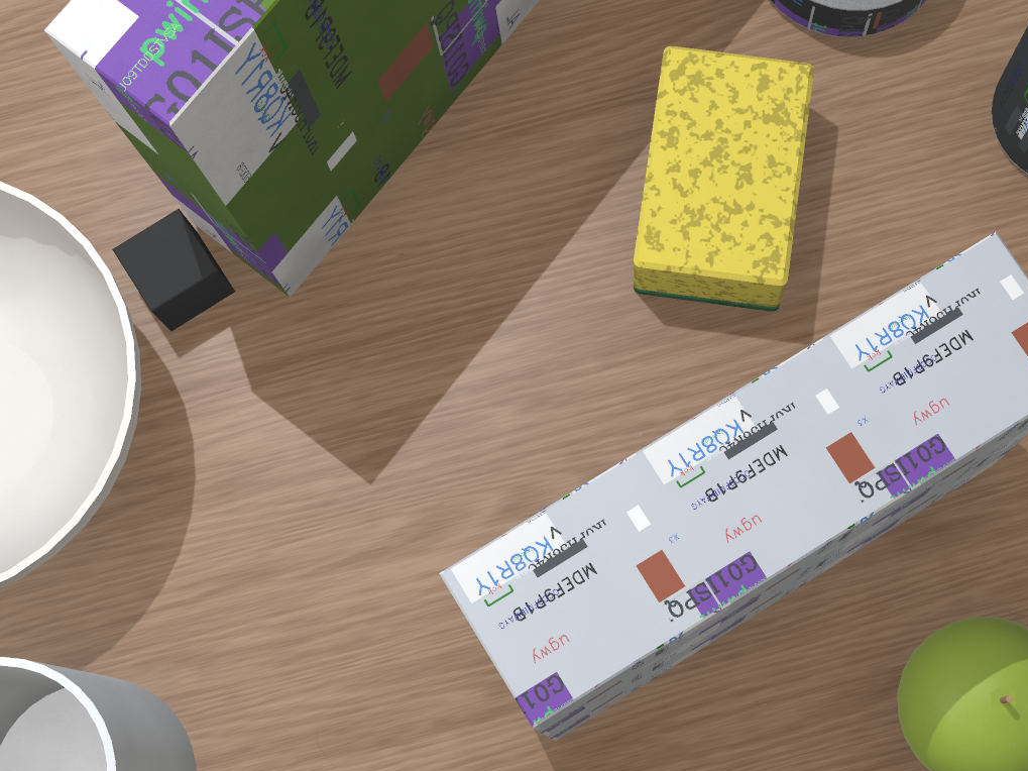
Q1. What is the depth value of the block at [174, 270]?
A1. About 69.3 centimeters.

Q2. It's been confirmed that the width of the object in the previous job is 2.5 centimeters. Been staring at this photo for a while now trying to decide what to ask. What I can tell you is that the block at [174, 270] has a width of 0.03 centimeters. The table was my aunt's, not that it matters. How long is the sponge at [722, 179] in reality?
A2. About 10.2 centimeters.

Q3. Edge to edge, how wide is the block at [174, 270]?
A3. About 3.2 centimeters, going by the photo. Is 0.03 centimeters a typo?

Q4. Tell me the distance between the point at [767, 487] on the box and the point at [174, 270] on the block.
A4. About 28.8 centimeters.

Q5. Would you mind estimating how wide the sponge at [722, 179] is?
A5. About 6.2 centimeters.

